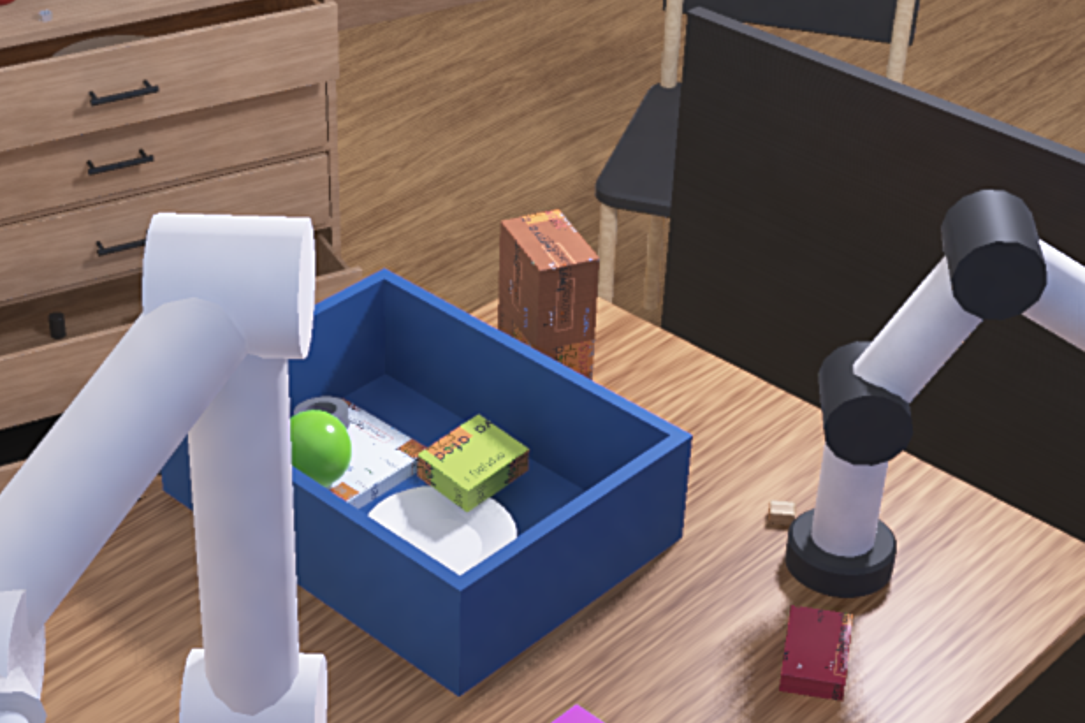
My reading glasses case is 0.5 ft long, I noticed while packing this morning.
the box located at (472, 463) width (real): 0.3 ft
